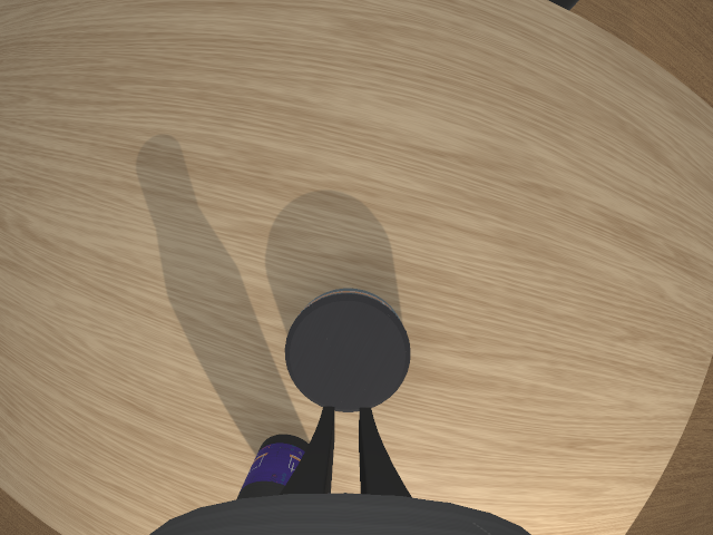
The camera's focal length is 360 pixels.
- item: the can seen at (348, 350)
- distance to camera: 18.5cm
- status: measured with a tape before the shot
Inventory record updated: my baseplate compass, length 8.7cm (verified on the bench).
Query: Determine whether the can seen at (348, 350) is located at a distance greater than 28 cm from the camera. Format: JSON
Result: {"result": false}
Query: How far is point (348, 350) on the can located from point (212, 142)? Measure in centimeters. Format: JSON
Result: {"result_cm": 15}
